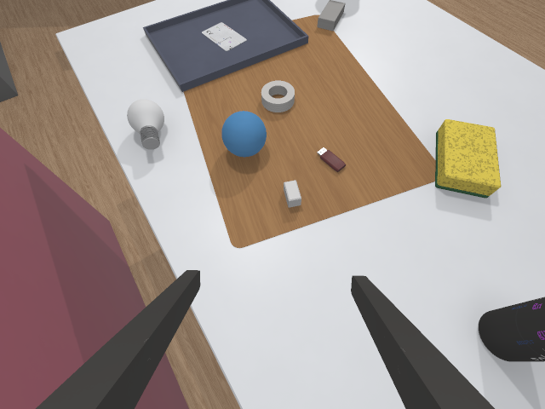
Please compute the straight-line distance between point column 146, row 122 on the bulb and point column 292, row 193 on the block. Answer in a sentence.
My estimate is 246mm.
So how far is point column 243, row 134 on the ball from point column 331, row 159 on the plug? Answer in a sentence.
They're about 138mm apart.
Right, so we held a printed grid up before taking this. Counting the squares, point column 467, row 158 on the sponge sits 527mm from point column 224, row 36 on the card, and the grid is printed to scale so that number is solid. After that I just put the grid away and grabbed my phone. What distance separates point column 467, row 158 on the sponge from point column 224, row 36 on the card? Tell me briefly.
527mm
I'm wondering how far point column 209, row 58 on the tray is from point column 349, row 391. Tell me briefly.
611mm
